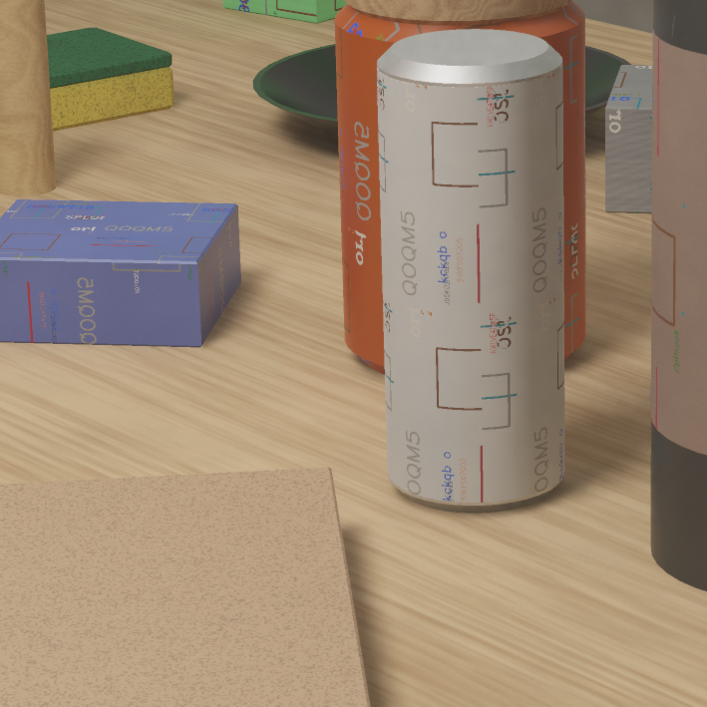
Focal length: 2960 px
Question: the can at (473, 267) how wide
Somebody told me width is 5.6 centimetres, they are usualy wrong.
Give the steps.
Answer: Depth ≈ 85.3 cm
Endpoints: (382, 271), (563, 270)
Span in the image = sqrt((563 - 382)^2 + (271 - 270)^2) = 181 px
Real span = depth * span in the image / focal length = 85.3 * 181 / 2960 = 5.2 cm
